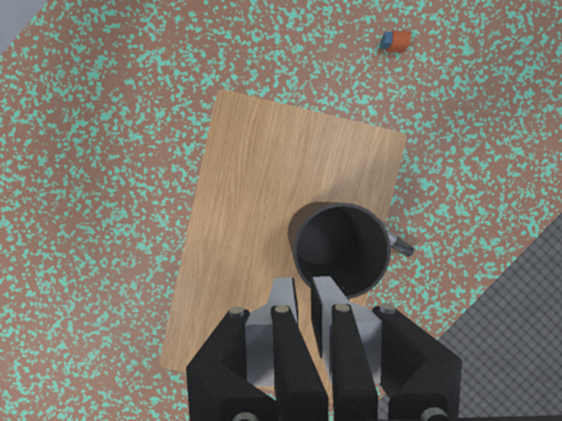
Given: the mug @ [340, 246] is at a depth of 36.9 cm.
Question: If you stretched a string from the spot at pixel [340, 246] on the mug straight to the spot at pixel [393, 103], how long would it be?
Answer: 23.7 cm

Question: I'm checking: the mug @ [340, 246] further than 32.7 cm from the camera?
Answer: yes

